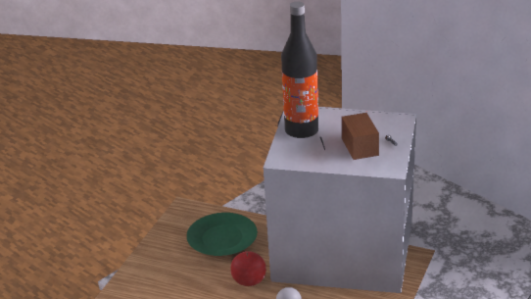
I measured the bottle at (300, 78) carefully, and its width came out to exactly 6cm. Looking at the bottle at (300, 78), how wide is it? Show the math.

Actual span = 6.0 cm (your figure)
There's nothing to calculate: the width is 6.0 cm.
